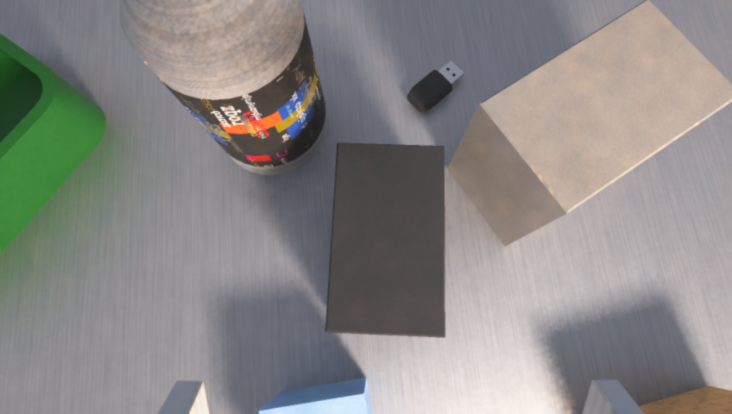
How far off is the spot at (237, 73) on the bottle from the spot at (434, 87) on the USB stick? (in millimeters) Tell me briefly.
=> Close to 138 millimetres.
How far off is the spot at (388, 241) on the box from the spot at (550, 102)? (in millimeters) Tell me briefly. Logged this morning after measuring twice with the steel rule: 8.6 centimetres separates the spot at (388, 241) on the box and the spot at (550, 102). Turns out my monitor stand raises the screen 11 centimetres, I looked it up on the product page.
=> 86 millimetres, going by the figure you gave.
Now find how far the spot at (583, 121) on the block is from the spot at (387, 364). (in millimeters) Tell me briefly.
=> Straight line: 149 millimetres.
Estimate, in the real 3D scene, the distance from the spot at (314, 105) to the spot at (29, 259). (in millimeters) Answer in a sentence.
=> It comes to 186 millimetres.
